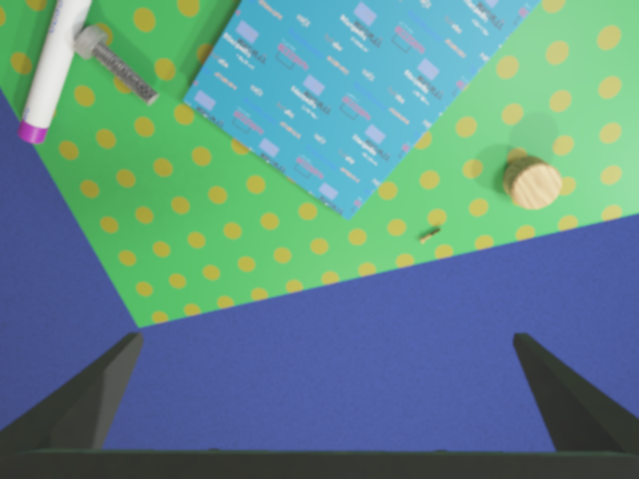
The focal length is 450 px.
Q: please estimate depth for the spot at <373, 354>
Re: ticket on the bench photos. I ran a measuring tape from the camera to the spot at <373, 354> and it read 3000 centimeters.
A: 3000 centimeters can't be right. It looks like about 134 centimeters.
